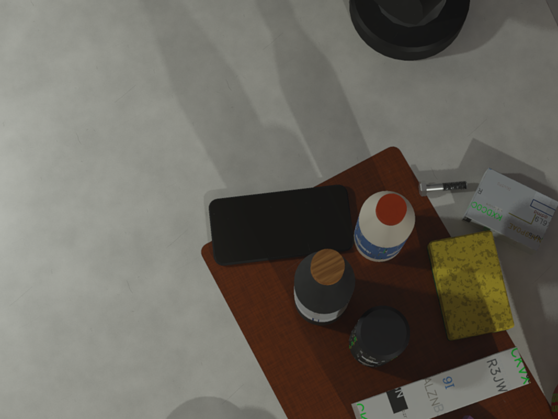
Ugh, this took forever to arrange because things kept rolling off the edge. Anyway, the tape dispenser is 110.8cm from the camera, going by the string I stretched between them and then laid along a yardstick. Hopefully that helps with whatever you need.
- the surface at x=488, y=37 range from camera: 112.5cm.
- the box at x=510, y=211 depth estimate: 105.2cm.
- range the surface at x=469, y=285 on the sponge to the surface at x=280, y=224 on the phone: 22.2cm.
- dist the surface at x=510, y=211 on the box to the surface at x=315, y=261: 31.7cm.
